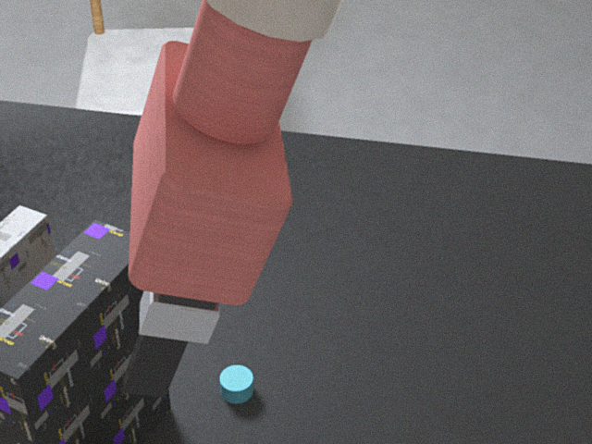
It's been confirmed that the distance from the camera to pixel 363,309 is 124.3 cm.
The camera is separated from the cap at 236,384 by 110.1 cm.
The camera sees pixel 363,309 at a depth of 124.3 cm.
